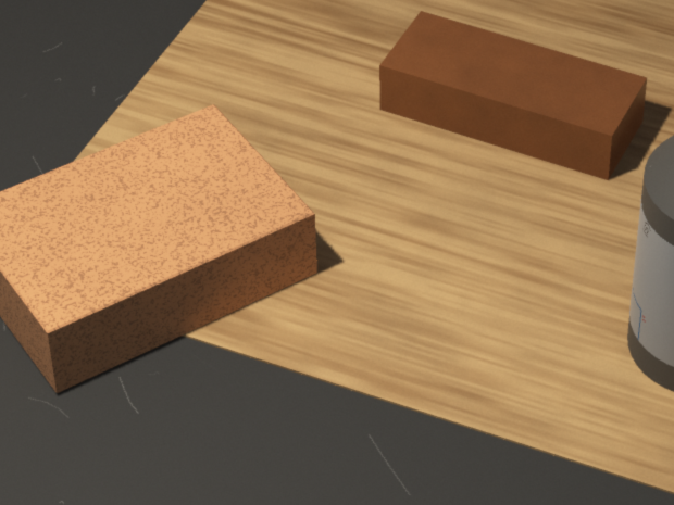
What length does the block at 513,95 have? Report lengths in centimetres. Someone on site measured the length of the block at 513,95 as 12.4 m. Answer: About 12.4 cm, going by the photo. Is 12.4 m a typo?
